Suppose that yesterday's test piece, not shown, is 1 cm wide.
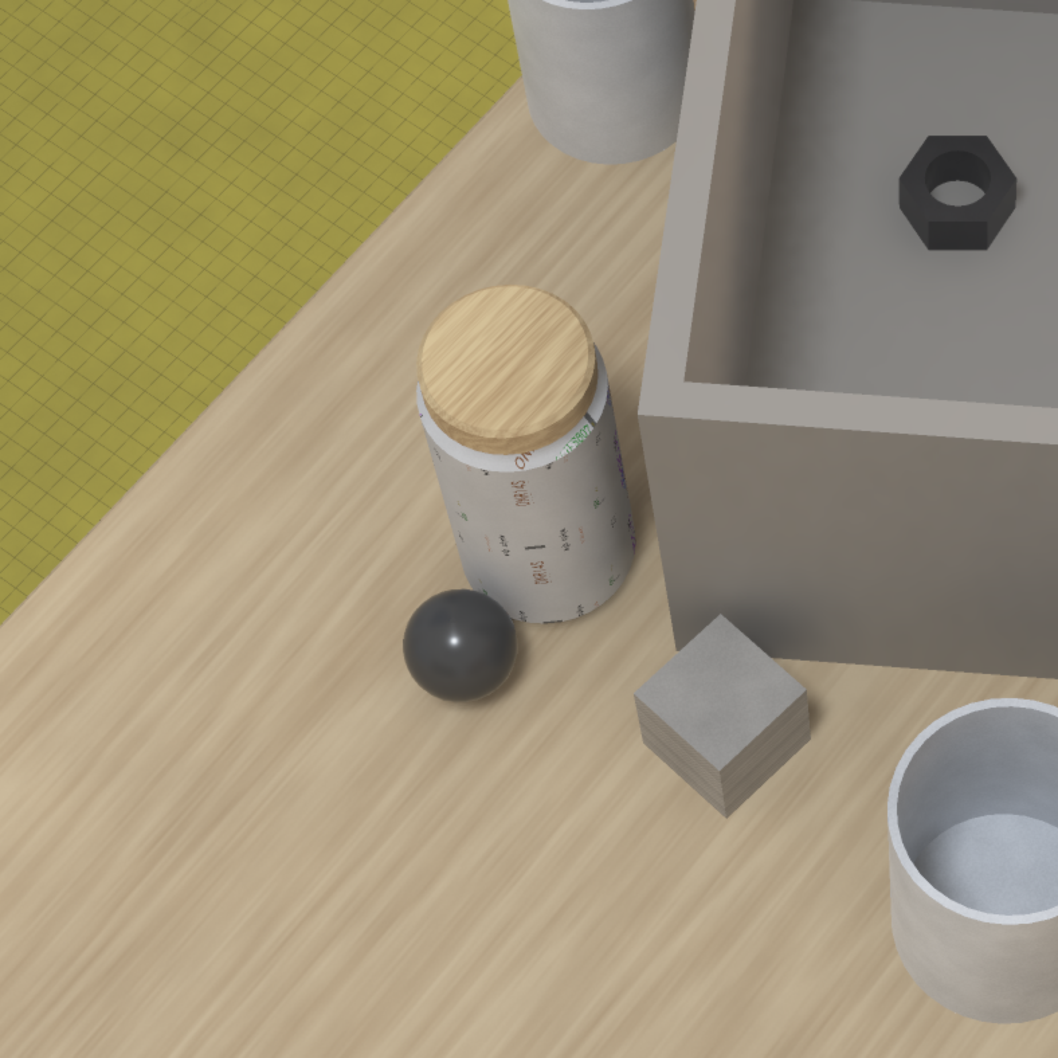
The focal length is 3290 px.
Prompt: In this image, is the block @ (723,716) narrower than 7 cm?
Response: yep

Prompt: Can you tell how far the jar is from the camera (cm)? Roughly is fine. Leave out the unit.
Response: 107

